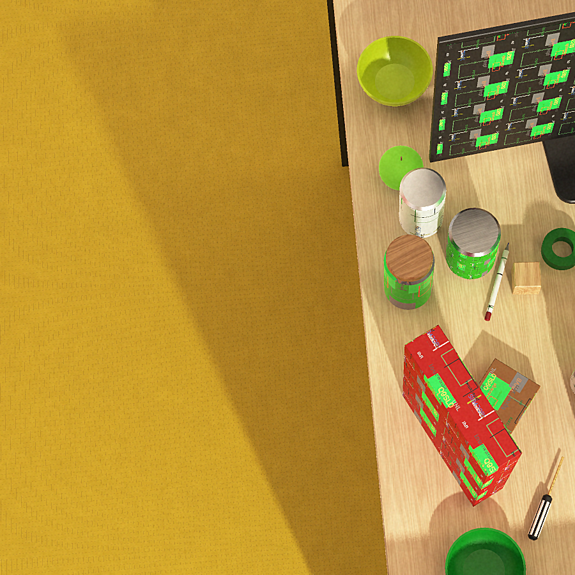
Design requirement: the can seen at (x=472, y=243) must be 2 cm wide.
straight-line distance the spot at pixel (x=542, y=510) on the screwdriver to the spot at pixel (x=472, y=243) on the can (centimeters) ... 39
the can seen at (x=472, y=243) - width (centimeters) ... 7
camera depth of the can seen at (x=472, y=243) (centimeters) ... 179
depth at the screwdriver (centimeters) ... 177
